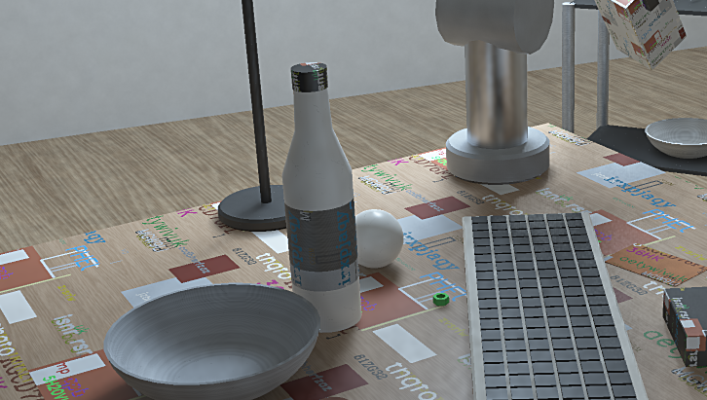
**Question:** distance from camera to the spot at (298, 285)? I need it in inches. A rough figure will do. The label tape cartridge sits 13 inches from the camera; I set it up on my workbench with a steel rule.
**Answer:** 42 inches

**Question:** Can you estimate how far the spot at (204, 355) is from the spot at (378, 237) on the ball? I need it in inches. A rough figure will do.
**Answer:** 8 inches

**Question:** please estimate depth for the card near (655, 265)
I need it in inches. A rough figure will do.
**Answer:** 45 inches

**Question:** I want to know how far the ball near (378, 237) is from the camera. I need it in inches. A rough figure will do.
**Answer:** 45 inches

